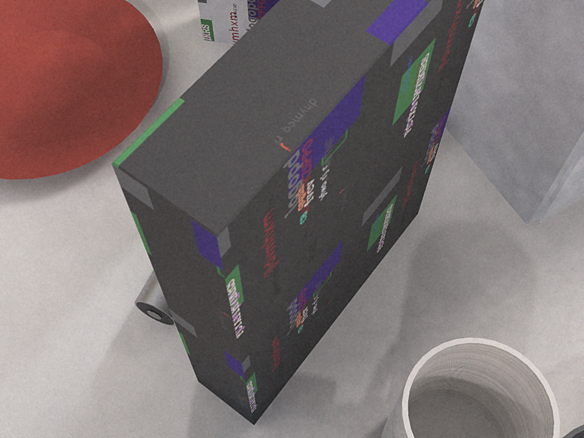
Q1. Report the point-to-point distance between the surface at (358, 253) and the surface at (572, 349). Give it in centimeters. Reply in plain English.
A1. Somewhere around 18cm.

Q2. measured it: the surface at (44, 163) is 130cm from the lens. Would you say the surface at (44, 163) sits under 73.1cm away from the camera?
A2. No

